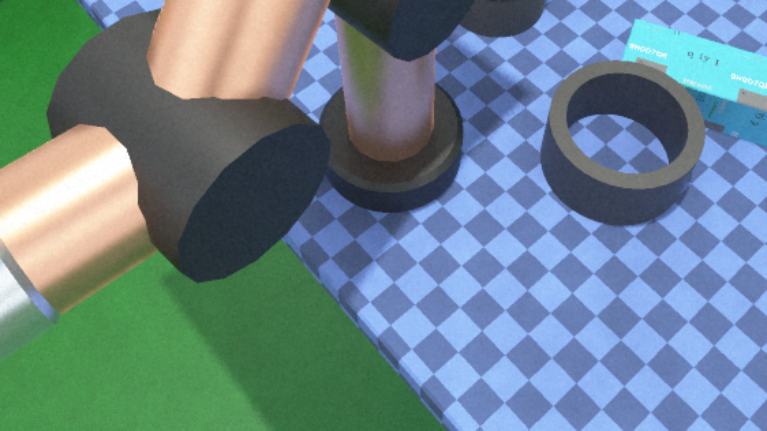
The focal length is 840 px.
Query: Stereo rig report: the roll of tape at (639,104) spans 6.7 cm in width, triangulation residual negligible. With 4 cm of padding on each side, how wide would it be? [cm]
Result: 14.7
